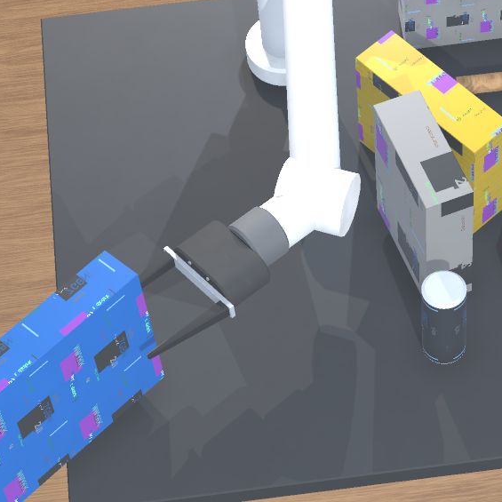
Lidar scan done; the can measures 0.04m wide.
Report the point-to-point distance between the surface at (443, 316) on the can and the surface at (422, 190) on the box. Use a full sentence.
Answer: The vector from the surface at (443, 316) on the can to the surface at (422, 190) on the box has a length of 0.12m.
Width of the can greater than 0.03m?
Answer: Yes
